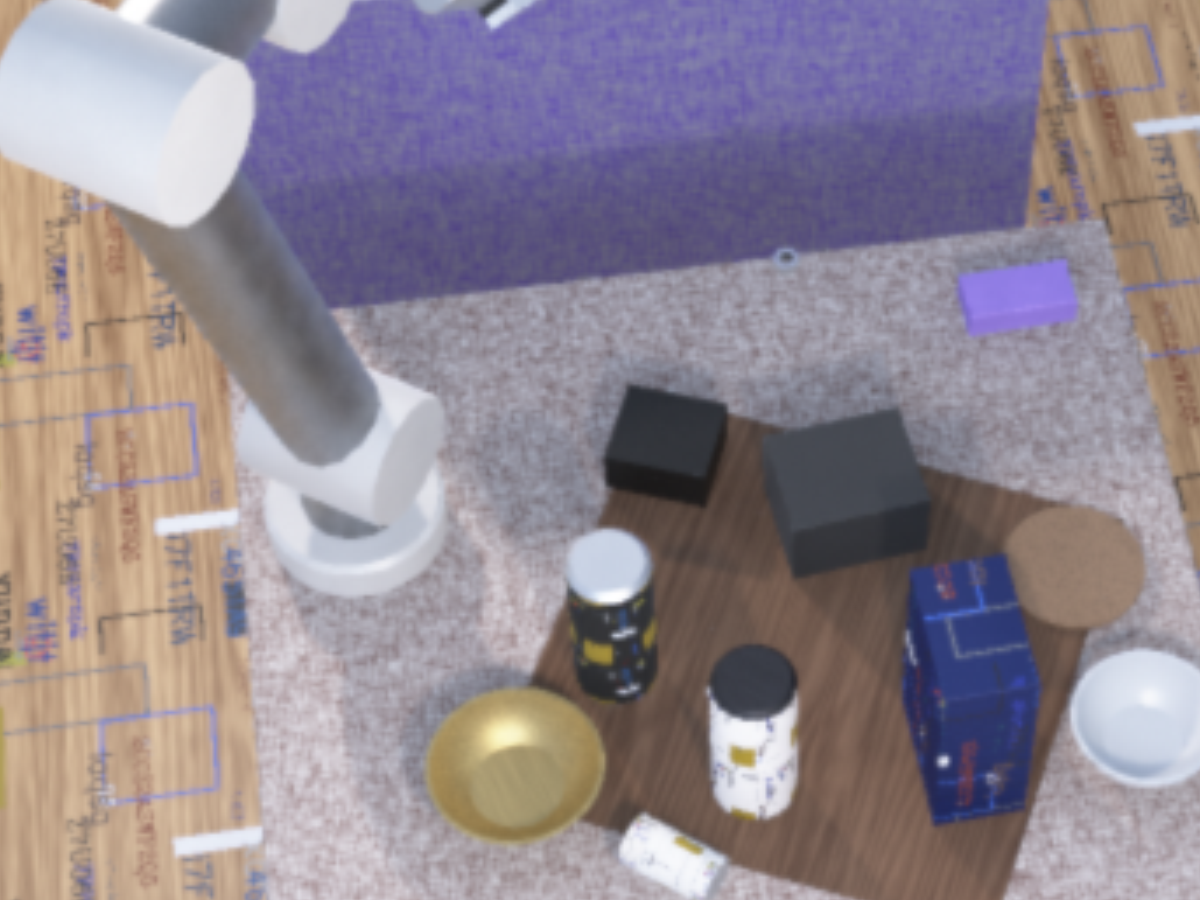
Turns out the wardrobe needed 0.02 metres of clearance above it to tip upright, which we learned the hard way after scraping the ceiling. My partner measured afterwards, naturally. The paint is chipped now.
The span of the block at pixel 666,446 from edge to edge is 0.07 metres.
